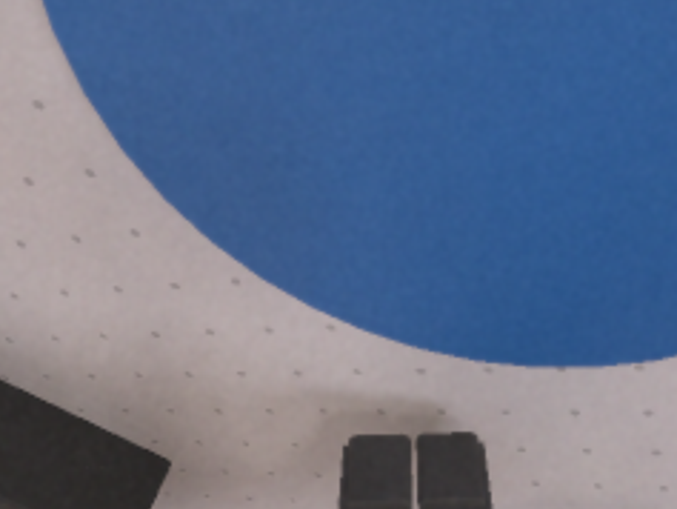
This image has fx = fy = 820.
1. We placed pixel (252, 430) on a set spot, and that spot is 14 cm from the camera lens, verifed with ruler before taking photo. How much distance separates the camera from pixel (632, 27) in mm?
The depth is 66 mm.
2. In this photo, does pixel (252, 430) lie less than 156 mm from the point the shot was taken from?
yes
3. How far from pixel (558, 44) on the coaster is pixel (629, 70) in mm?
I get 6 mm.
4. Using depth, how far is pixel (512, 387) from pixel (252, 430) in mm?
Straight line: 50 mm.
